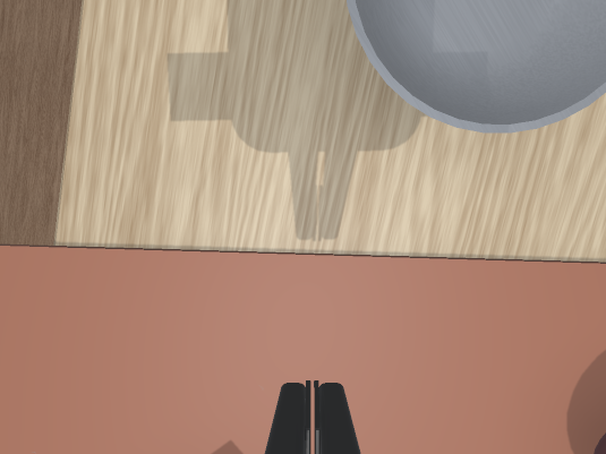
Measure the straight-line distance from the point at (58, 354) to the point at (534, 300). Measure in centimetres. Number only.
21.4

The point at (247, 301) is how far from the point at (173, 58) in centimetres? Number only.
10.8

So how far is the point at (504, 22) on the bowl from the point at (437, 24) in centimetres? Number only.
2.7

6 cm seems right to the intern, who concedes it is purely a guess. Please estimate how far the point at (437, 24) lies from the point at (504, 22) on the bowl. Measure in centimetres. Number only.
2.7

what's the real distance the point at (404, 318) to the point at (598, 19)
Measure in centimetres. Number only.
13.9

